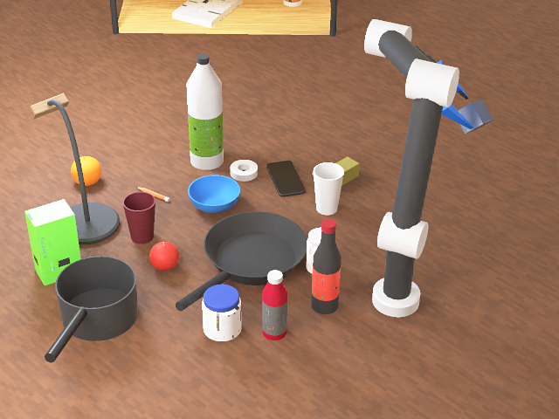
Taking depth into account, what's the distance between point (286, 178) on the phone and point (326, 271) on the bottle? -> 0.52m
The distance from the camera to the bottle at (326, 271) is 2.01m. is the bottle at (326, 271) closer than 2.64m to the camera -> Yes
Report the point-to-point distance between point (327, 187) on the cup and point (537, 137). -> 0.65m
